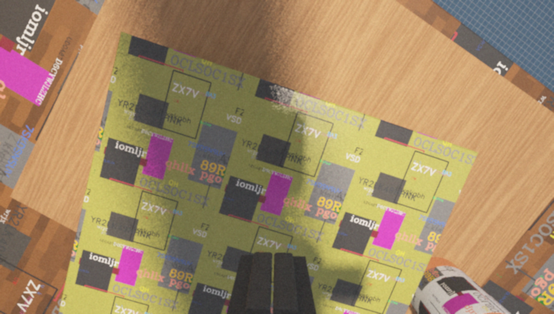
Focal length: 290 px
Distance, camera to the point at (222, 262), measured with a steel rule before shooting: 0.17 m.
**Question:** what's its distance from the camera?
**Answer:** 0.17 m

